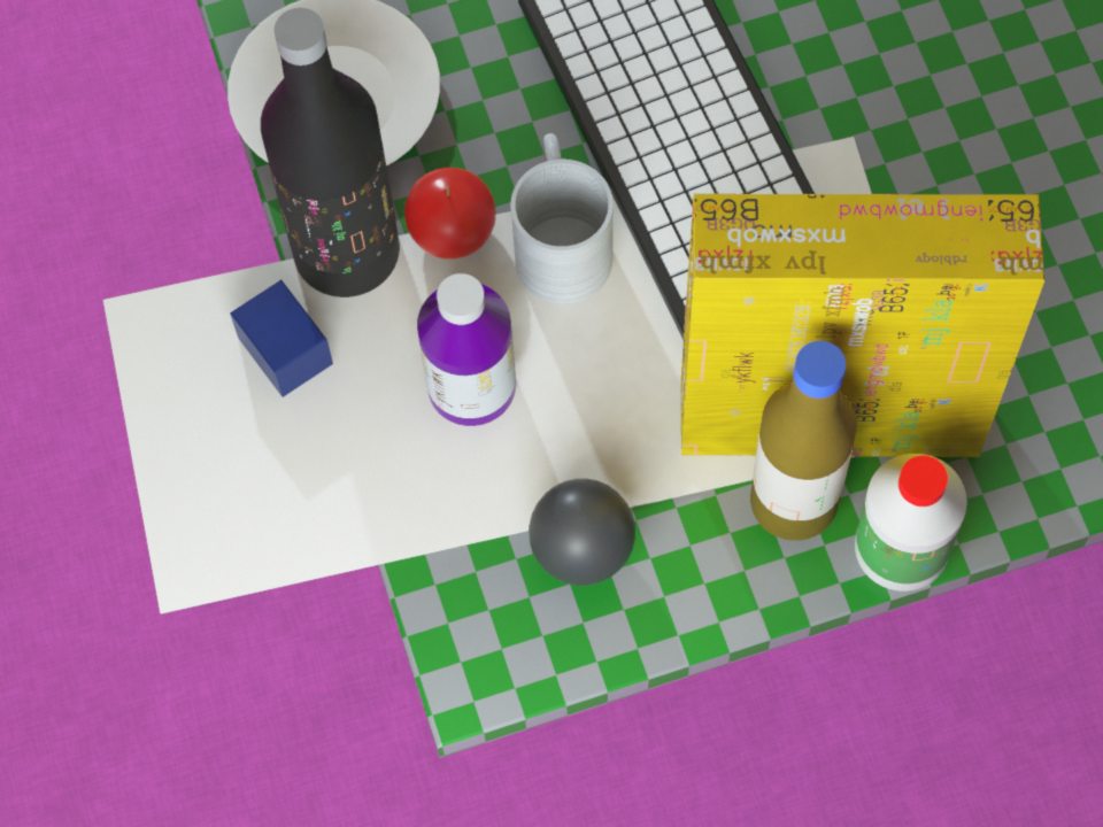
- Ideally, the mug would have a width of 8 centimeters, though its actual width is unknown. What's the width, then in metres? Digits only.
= 0.07
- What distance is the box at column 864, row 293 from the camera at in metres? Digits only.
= 1.5
